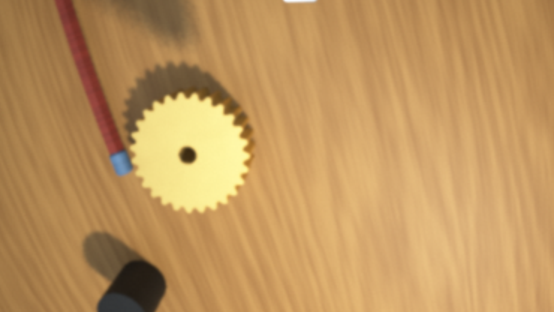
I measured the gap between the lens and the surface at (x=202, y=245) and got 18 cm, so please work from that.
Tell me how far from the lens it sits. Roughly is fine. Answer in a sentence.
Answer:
Measured from the camera, the surface at (x=202, y=245) is 18 cm away.
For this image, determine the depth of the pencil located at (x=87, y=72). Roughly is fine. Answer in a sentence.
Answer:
The scene depth at the pencil located at (x=87, y=72) is 16 cm.
